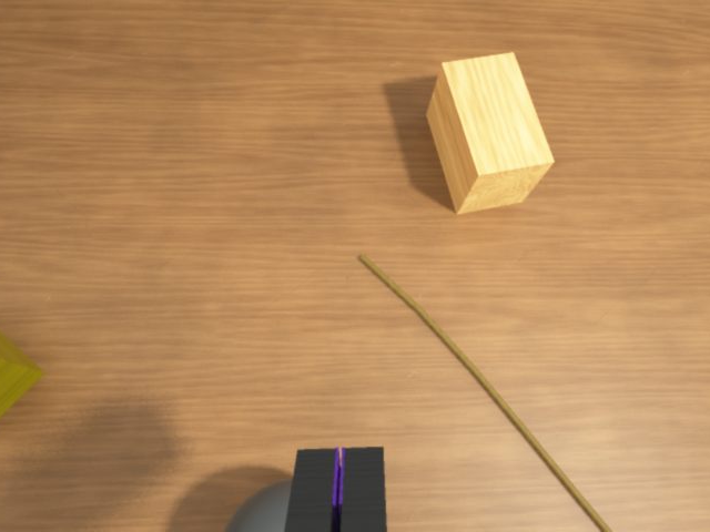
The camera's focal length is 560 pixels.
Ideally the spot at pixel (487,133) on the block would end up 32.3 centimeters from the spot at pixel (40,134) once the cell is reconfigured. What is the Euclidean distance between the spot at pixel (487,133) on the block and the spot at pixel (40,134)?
It comes to 22.2 centimeters.

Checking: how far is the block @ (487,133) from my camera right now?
It's roughly 25.6 centimeters from the lens.

